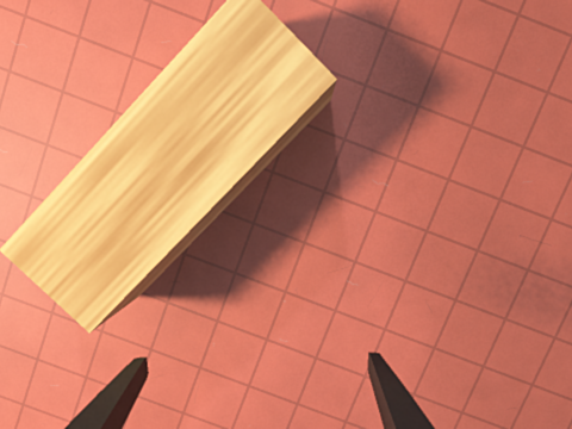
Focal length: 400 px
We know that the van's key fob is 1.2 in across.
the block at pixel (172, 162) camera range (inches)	6.6
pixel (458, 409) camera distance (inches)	8.8
